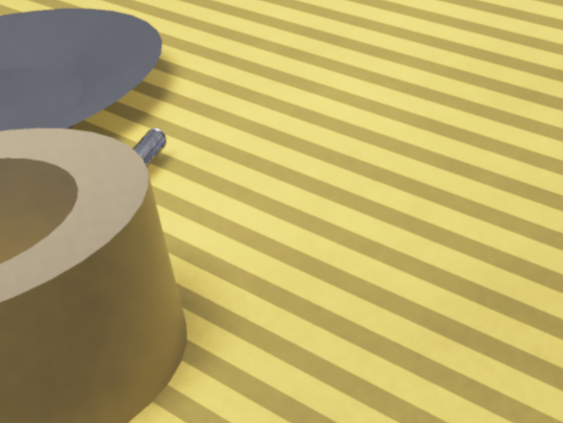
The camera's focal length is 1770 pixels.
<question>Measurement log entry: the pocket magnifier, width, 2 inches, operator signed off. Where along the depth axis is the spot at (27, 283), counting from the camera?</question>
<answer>~17 inches.</answer>
